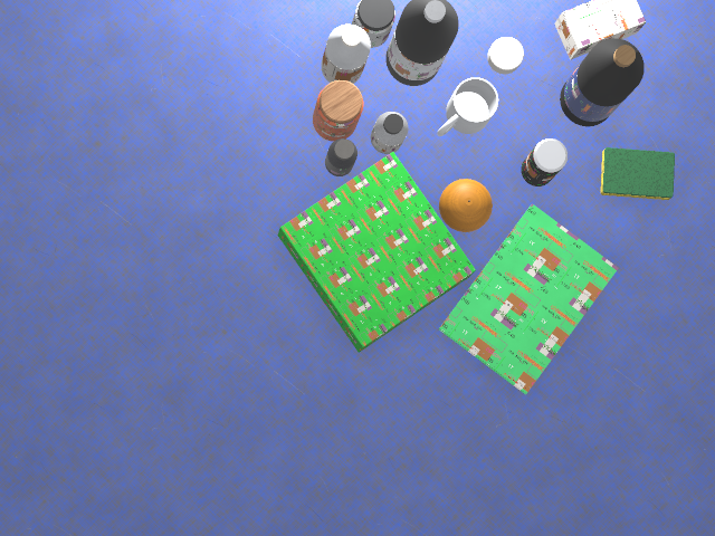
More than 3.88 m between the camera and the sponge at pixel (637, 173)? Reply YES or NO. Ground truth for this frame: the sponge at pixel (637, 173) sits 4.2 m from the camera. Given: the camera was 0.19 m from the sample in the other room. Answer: YES
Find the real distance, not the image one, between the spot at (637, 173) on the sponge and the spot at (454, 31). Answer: 0.5 m
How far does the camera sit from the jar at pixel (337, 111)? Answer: 4.02 m
